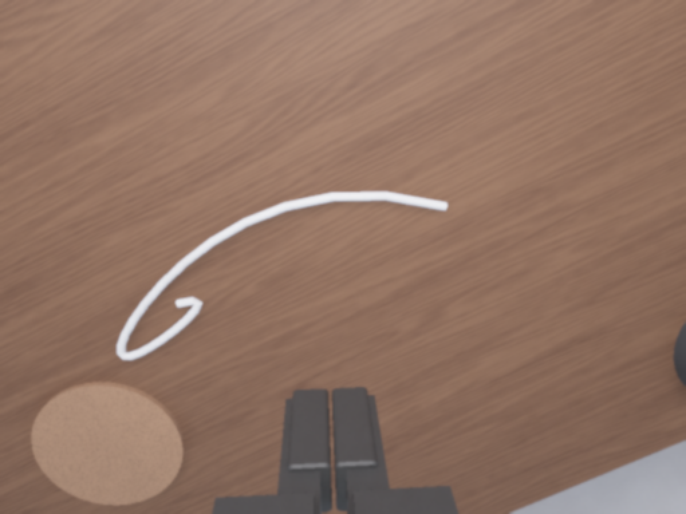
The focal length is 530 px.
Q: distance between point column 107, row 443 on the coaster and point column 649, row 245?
14.2 inches.
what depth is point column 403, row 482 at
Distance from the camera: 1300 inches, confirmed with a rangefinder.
About 14.7 inches, going by the photo. Is 1300 inches a typo?
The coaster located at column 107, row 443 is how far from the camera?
13.6 inches.
